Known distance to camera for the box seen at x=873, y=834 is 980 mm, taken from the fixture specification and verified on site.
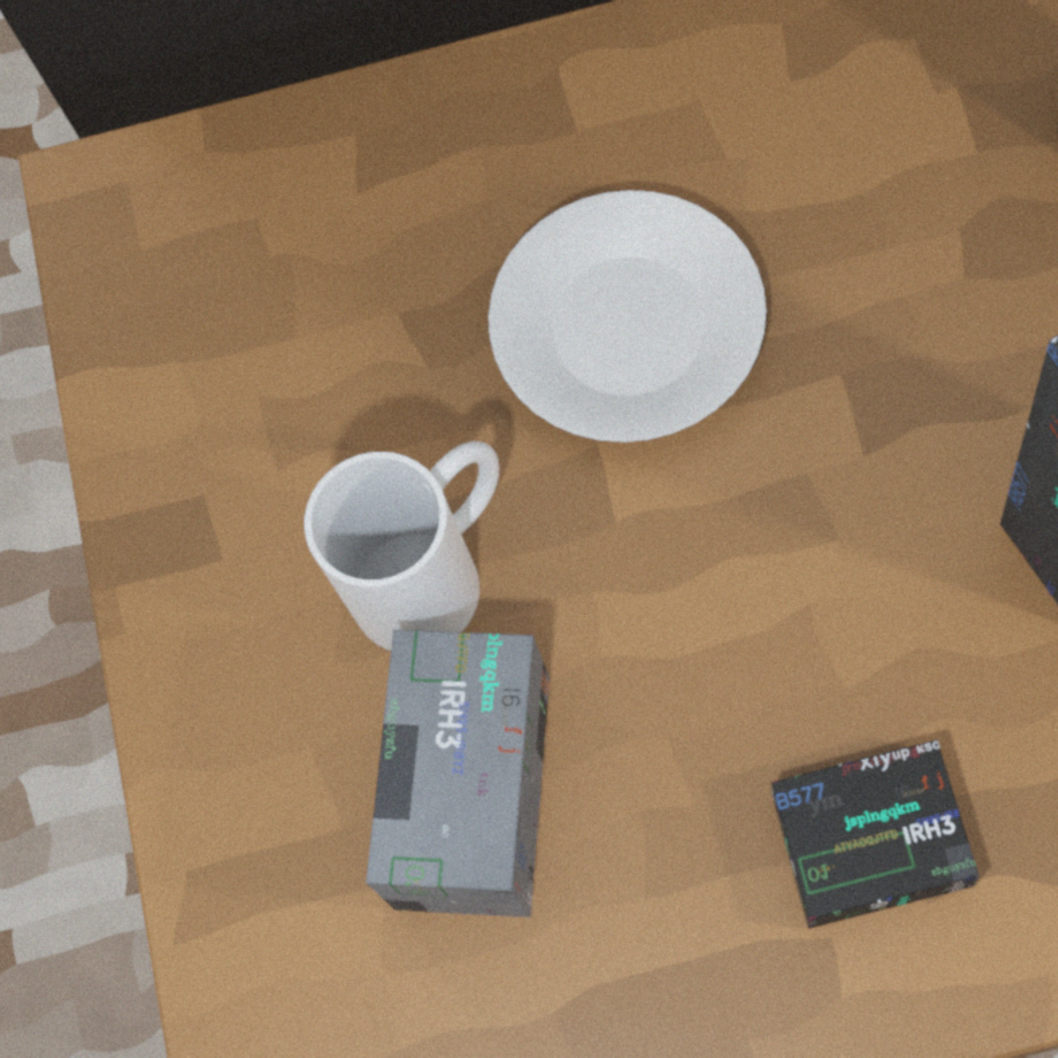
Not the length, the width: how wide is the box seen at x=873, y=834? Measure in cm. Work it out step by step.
Depth = 98.0 cm (as stated)
Edge pixels: (788, 855), (959, 812)
Span in pixels = √((959 − 788)² + (855 − 812)²) = 176 px
Focal length ≈ 2060 px
Real span = depth × span in pixels / focal length = 98.0 × 176 / 2060 = 8.4 cm
